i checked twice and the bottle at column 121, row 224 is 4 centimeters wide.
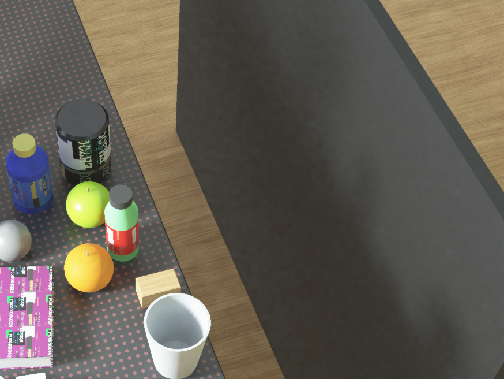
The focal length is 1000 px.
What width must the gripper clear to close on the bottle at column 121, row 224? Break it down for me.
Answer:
True span = 4.0 cm, as given
No estimate is needed, so the answer is 4.0 cm.
